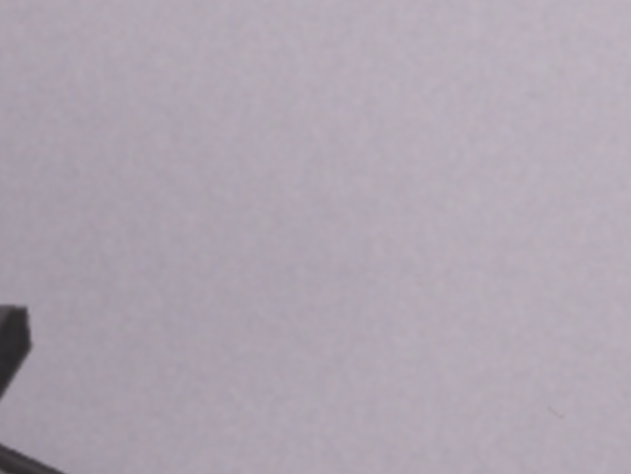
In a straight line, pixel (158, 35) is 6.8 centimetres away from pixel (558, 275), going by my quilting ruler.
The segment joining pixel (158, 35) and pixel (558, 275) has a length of 6.8 centimetres.
